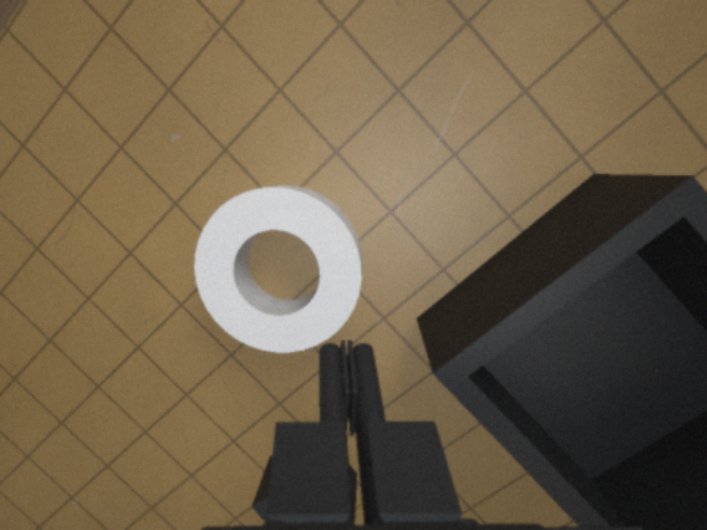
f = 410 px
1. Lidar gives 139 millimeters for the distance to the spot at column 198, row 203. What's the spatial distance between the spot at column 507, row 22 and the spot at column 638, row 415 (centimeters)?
13.5cm
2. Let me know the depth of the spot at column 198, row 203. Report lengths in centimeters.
The camera is 13.9cm from the spot at column 198, row 203.
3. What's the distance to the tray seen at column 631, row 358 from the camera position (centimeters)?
The depth is 14.2cm.
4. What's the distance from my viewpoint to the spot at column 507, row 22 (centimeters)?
Depth: 12.3cm.
